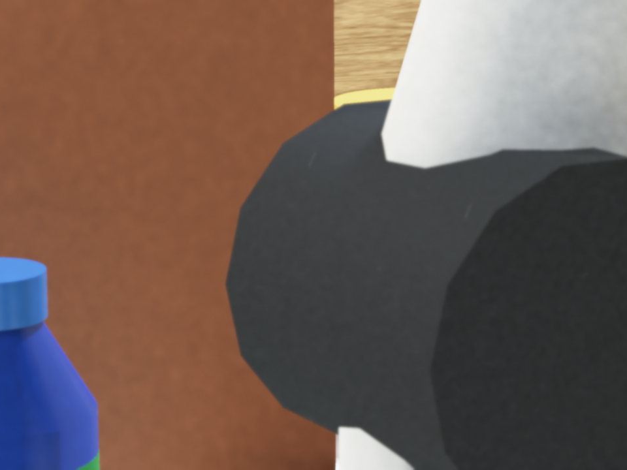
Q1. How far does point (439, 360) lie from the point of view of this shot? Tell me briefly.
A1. The range from the camera to point (439, 360) is 57 cm.

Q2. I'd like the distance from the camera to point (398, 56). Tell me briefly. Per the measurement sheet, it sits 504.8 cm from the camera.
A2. The depth of point (398, 56) is 504.8 cm.

